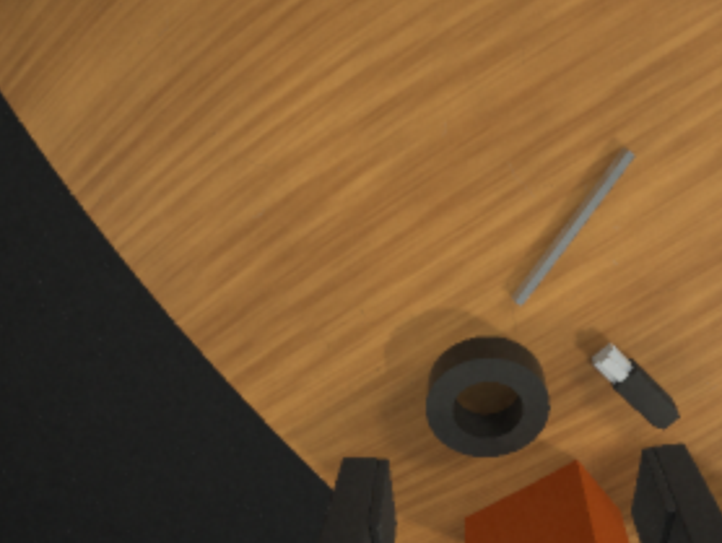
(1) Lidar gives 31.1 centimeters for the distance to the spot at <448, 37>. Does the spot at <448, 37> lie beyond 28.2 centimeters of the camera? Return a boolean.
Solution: true
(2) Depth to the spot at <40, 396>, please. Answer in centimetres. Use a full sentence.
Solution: The z-distance from the camera to the spot at <40, 396> is 201.3 centimeters.
